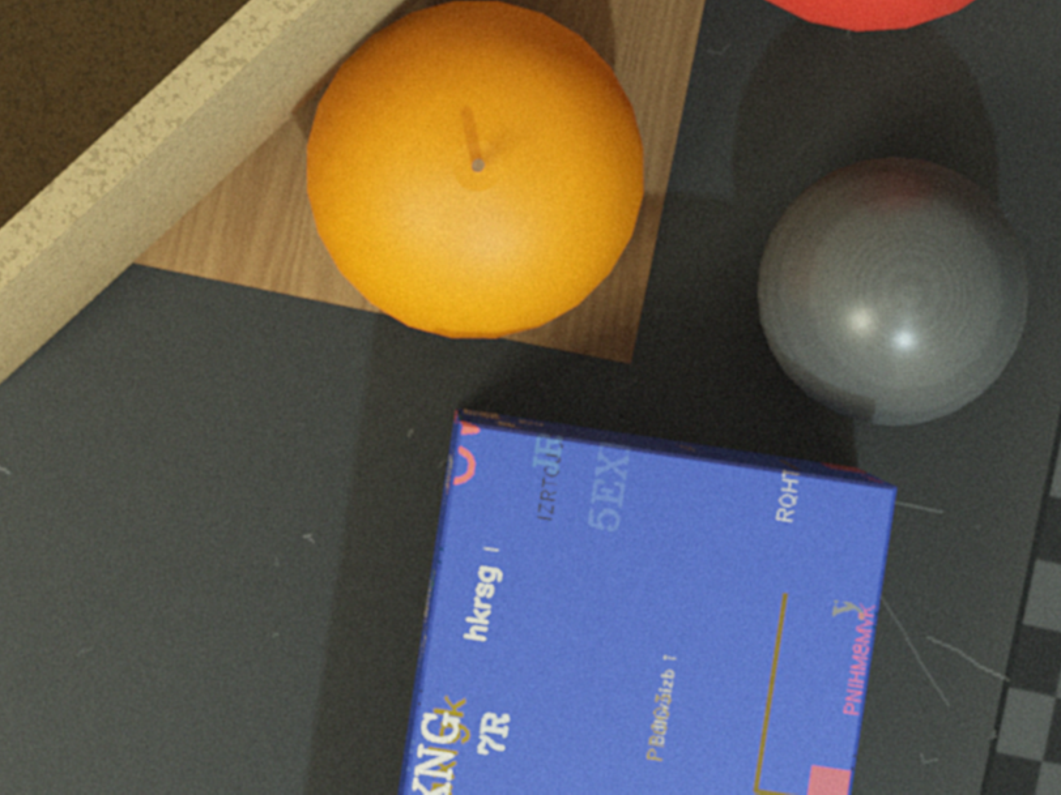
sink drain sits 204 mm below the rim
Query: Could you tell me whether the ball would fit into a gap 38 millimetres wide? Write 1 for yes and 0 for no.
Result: 0
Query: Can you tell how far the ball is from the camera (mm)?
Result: 760 millimetres from the camera.
